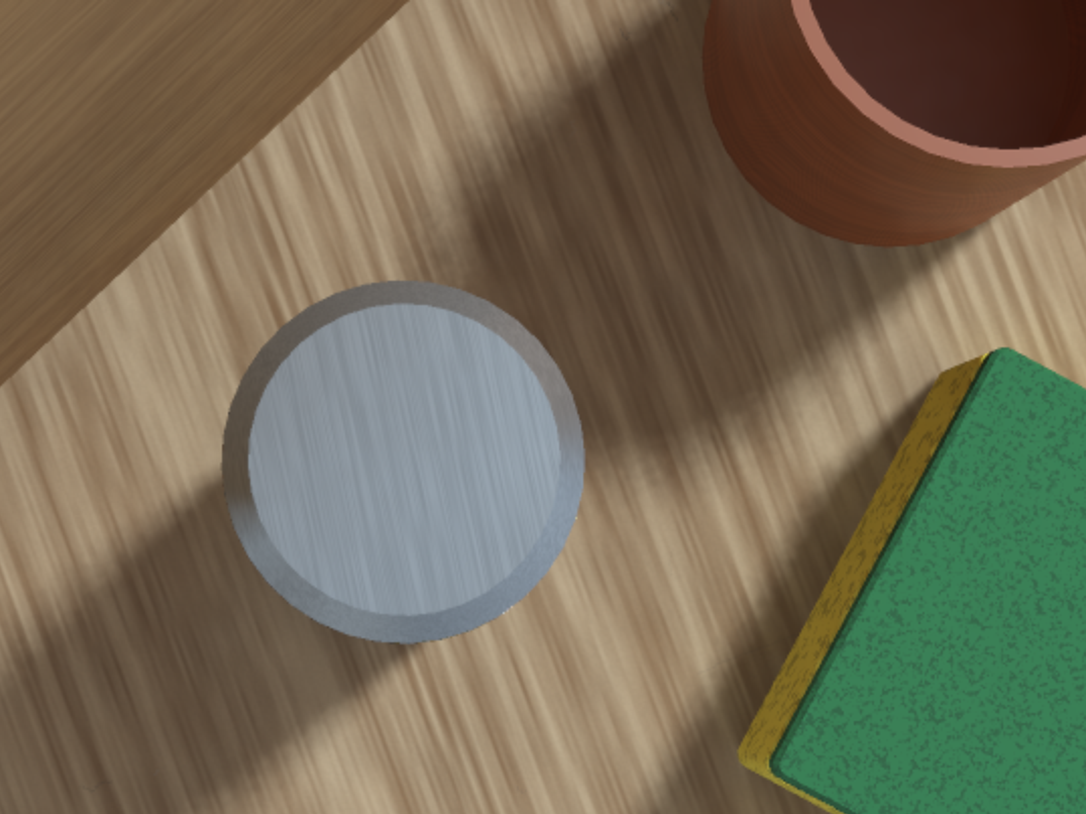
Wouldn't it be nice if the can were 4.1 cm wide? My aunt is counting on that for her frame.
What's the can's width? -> Approximately 5.2 cm.
